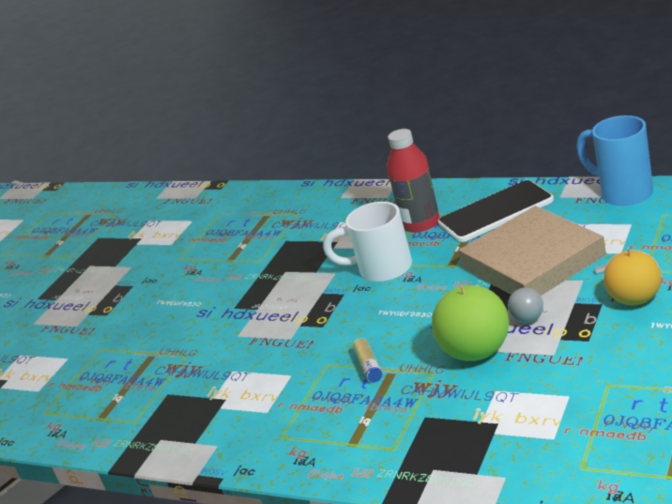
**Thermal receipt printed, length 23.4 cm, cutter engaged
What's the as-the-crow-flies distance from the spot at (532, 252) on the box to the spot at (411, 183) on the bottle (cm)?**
20.2

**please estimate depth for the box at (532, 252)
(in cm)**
134

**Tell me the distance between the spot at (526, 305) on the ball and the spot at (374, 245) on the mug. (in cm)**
22.8

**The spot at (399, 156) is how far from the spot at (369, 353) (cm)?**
30.2

